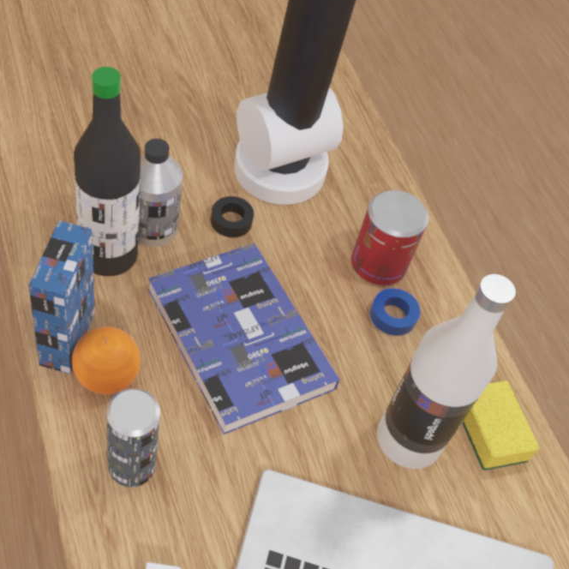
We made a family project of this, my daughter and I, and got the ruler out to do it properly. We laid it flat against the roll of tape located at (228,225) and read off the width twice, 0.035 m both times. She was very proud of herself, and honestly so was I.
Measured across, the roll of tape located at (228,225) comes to 0.035 m.
